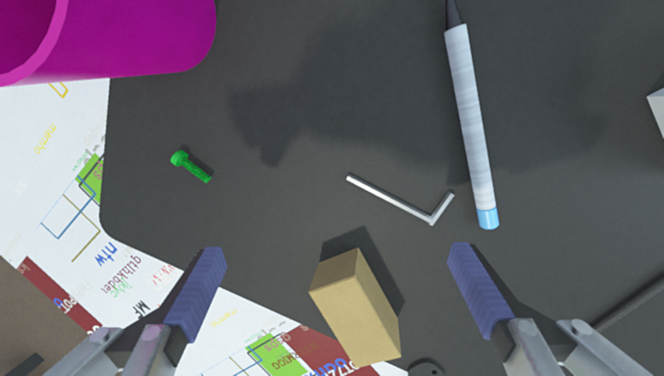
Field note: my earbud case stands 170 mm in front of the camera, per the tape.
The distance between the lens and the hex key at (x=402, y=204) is 148 mm.
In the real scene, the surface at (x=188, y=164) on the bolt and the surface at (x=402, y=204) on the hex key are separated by 128 mm, point to point.
